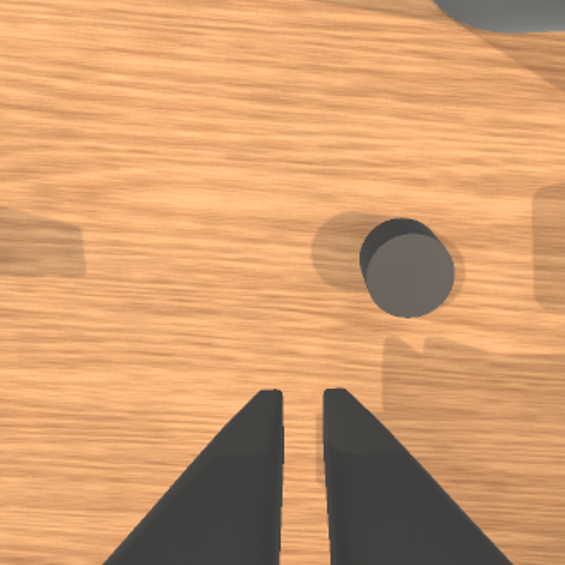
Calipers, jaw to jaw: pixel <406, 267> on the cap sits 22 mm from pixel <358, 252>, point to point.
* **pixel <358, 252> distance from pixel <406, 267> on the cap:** 22 mm
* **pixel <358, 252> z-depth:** 212 mm
